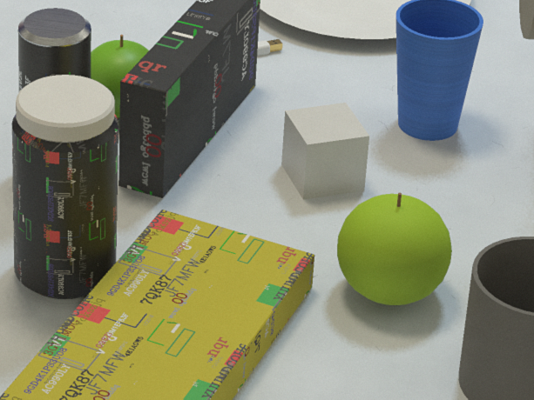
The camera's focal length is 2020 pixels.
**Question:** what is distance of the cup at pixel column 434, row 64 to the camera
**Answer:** 1.54 m

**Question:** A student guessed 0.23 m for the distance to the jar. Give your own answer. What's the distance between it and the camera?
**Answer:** 1.35 m

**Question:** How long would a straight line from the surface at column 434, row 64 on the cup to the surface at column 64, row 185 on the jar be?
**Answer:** 0.35 m

